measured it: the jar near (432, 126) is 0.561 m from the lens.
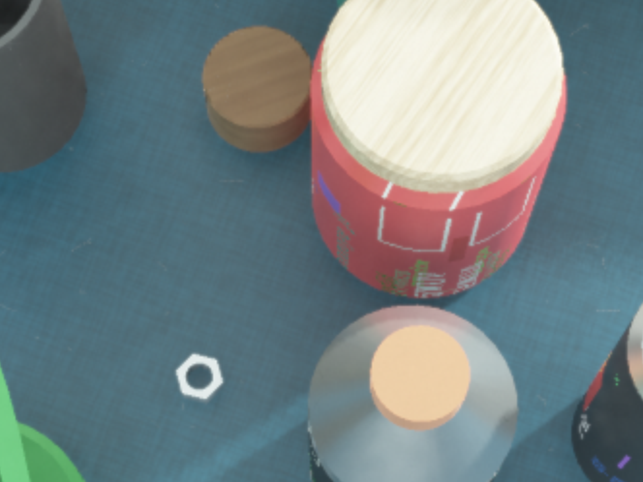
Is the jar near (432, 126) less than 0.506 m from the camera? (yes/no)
no

